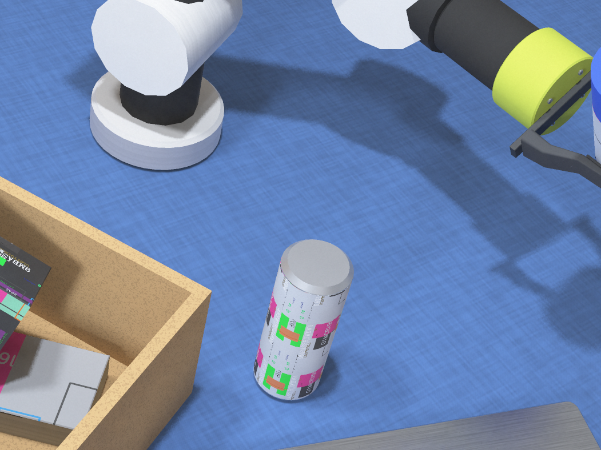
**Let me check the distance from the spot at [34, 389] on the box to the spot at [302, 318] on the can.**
About 198 millimetres.

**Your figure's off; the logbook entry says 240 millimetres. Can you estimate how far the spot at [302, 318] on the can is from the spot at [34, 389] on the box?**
240 millimetres.

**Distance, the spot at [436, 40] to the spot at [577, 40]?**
About 510 millimetres.

